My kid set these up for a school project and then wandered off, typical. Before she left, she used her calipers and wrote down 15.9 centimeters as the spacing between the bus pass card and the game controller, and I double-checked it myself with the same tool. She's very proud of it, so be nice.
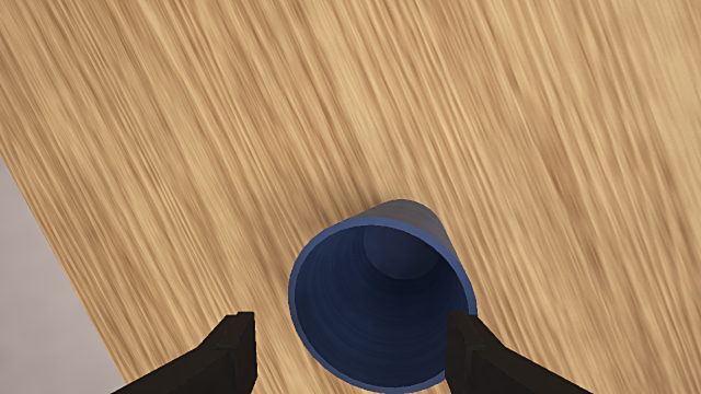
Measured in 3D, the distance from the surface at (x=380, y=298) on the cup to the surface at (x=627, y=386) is 14.5 centimeters.
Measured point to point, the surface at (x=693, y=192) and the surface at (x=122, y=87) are 33.5 centimeters apart.
